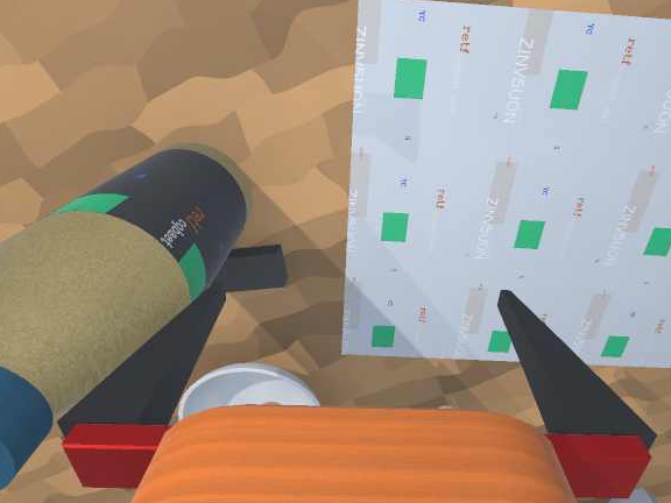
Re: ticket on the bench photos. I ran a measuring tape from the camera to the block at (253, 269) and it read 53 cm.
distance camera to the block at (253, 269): 53 cm
